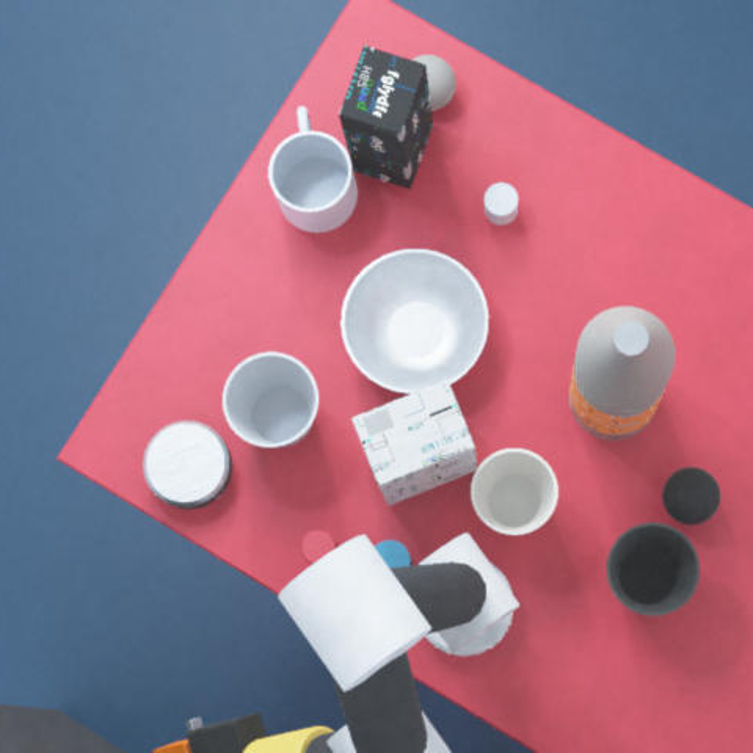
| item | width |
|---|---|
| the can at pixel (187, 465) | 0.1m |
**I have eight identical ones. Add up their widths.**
0.8m

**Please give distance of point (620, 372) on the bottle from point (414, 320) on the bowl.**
0.39m

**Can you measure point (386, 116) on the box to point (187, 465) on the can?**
0.46m

